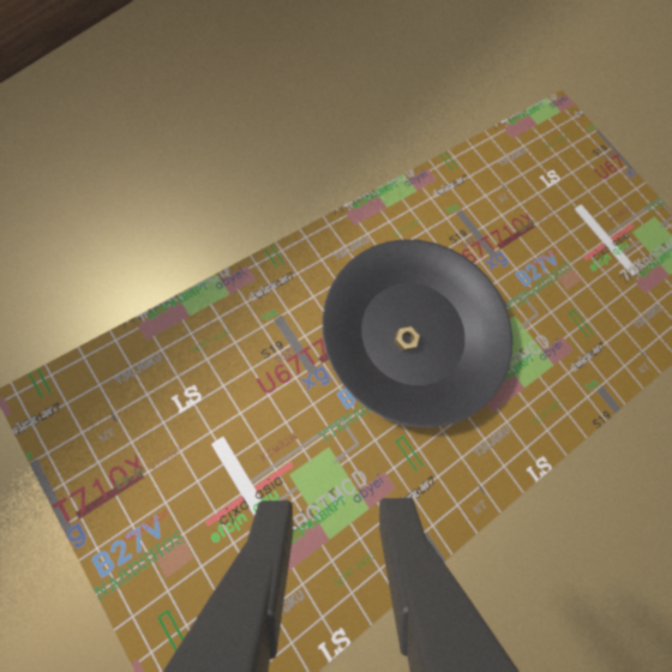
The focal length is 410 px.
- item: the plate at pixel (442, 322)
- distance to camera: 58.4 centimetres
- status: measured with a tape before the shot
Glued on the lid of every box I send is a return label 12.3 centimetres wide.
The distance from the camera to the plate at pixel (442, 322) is 58.4 centimetres.
